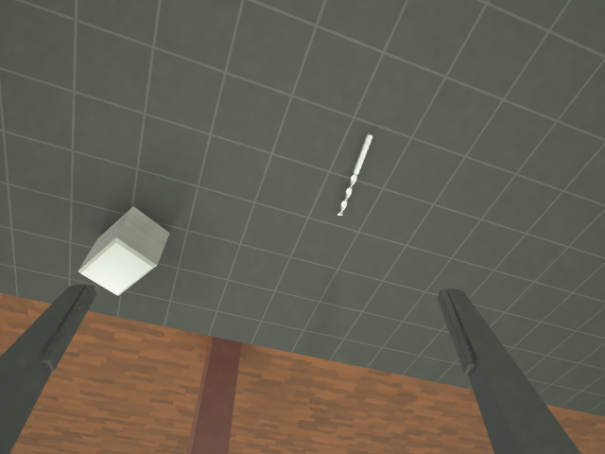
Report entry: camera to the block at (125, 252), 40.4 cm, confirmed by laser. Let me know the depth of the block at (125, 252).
I'll go with the given 40.4 cm.
